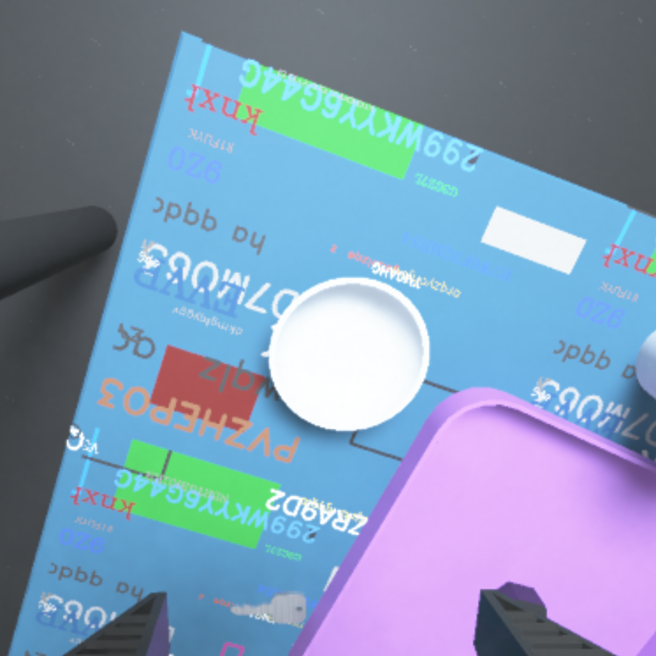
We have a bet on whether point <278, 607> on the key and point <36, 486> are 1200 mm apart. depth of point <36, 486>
1189 mm

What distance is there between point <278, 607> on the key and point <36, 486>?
1043 mm

